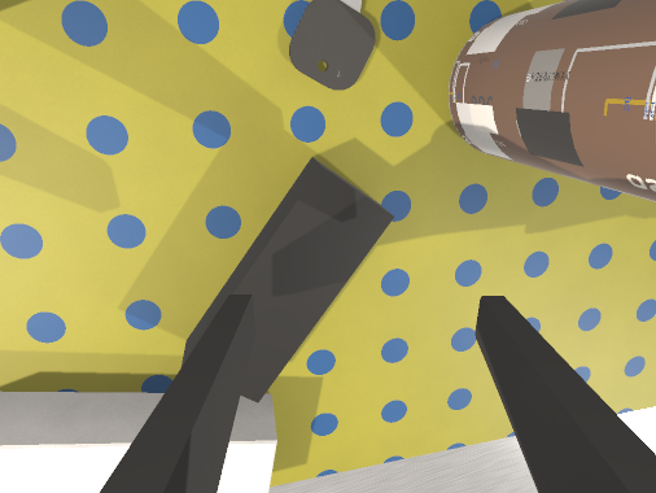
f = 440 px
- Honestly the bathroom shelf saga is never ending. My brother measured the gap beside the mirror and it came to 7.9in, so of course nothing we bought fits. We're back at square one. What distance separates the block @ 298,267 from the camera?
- 6.5in.
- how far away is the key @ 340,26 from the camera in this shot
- 6.1in.
